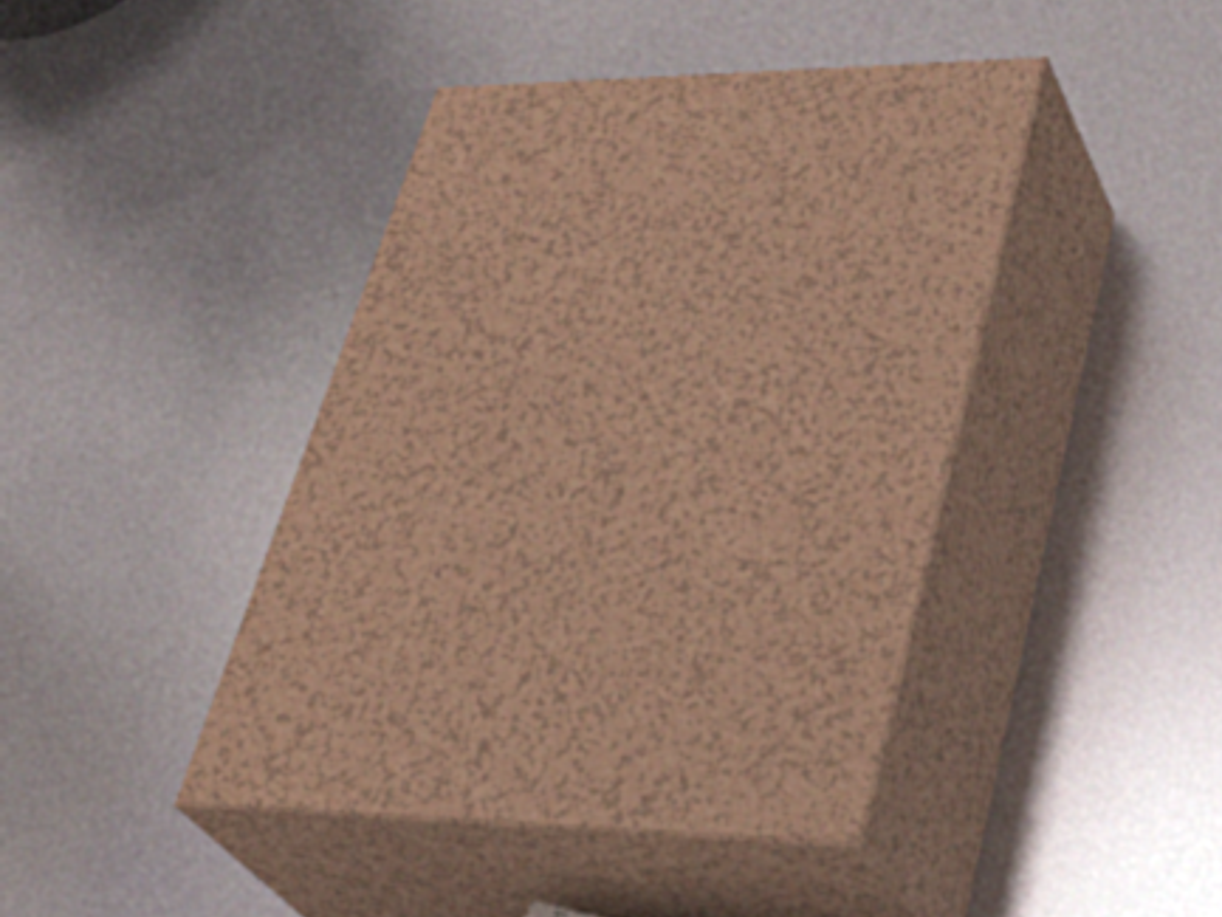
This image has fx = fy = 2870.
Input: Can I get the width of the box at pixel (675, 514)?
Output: 146mm
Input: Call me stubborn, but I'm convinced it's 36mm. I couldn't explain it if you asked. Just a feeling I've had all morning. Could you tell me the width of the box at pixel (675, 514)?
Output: 146mm
